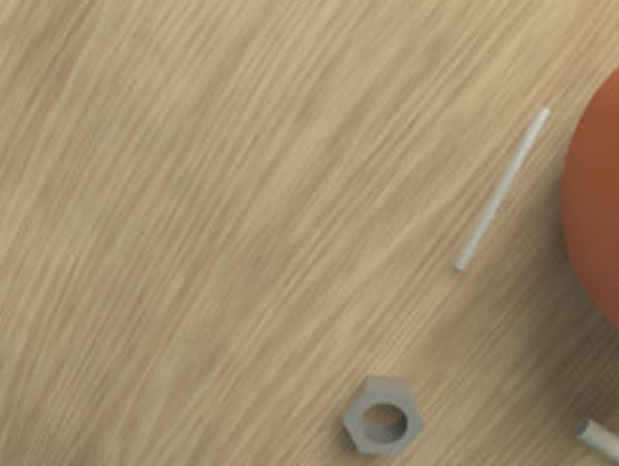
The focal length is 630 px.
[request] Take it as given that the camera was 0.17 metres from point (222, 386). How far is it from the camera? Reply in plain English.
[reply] That's given as 0.17 metres.
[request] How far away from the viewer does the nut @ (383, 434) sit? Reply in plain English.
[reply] 0.163 metres.
